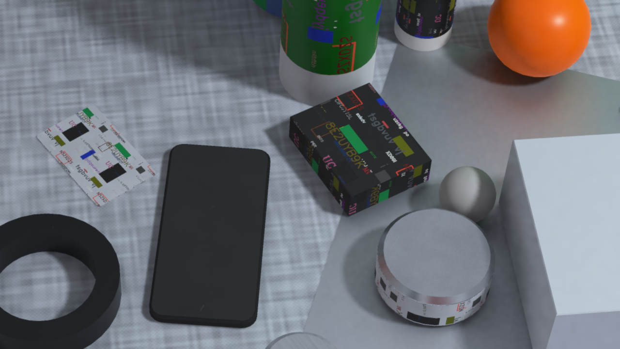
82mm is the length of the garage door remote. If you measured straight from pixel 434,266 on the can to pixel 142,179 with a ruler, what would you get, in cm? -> Approx. 23.8 cm
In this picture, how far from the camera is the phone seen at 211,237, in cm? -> Approx. 123 cm
